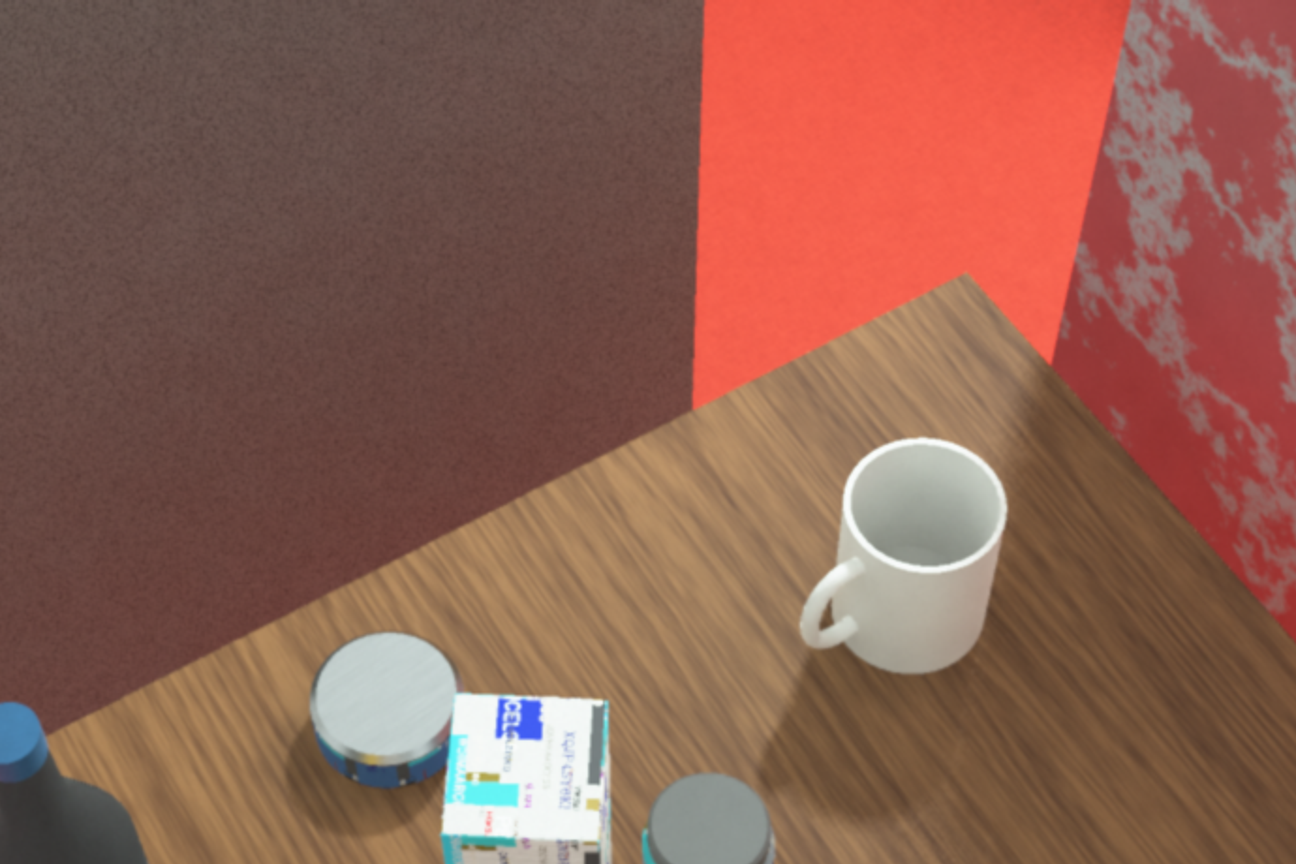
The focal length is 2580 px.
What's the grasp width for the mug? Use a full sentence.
The mug measures 8.7 cm across.
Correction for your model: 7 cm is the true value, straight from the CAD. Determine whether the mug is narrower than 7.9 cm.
Yep.
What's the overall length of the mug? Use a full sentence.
Along its longest axis, the mug measures 10.4 cm.
